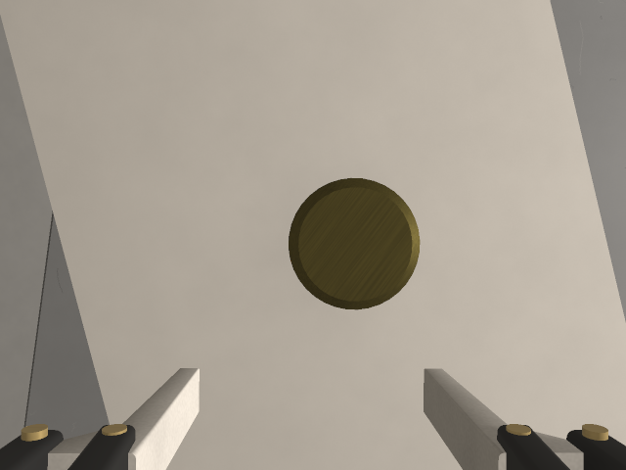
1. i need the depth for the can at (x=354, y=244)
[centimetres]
20.2
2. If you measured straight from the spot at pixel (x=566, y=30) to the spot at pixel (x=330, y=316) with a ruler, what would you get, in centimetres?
24.3
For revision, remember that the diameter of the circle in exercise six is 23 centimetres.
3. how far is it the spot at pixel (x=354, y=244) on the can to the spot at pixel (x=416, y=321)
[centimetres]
15.6
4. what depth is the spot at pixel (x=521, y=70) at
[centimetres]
33.6
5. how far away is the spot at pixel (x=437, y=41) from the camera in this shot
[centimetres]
33.5
